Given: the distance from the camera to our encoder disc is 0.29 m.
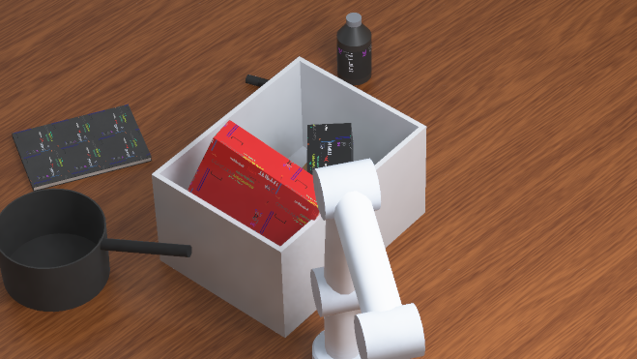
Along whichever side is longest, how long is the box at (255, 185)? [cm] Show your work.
Depth ≈ 403.0 cm
Edges: (205, 153), (315, 219)
Span in pixels = √((315 − 205)² + (219 − 153)²) = 128 px
Focal length ≈ 2330 px
Real span = depth × span in pixels ÷ focal length = 403.0 × 128 ÷ 2330 = 22.1 cm
